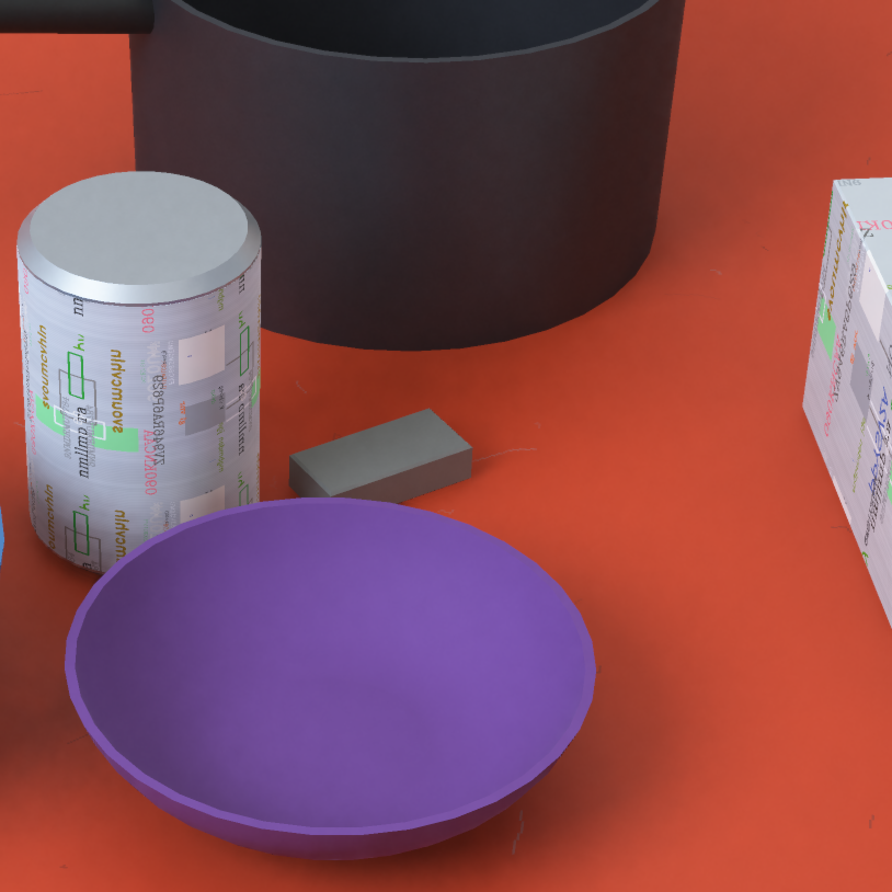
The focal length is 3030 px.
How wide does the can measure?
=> 7.2 centimetres
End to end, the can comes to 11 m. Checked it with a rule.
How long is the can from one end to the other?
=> That 11 m doesn't fit this picture. I'd estimate 11.4 centimetres.
